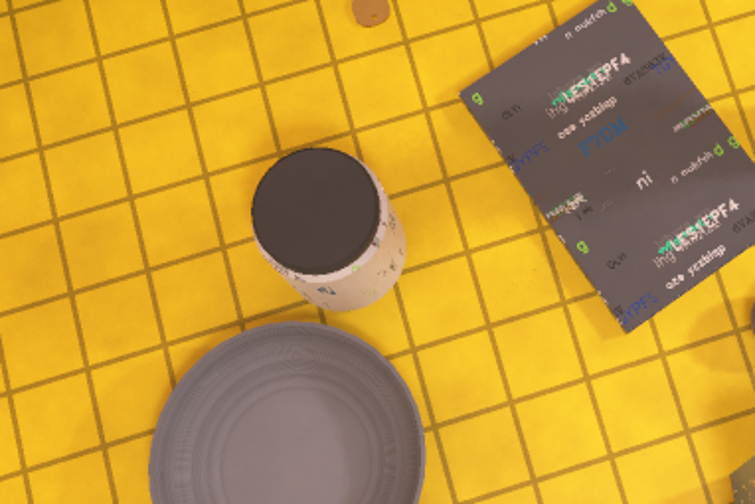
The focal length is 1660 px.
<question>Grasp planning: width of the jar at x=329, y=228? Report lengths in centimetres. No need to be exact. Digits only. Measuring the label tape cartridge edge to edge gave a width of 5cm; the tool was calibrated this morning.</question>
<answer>8</answer>
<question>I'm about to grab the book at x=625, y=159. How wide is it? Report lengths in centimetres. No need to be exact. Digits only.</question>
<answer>13</answer>
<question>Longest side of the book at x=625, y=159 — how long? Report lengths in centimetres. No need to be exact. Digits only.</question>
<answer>19</answer>
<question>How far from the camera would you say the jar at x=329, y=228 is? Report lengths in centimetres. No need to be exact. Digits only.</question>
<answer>96</answer>
